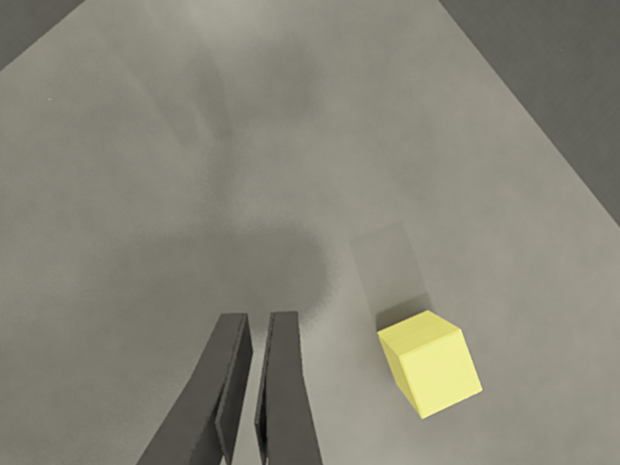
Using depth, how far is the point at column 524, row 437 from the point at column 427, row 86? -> 23.2 cm.
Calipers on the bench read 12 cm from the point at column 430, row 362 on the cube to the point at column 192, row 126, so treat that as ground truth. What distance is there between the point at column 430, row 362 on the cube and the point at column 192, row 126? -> 12 cm.
